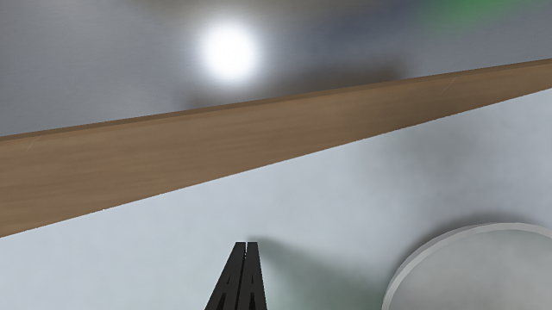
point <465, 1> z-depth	25 in
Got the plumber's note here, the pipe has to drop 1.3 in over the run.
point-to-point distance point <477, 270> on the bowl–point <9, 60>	41 in
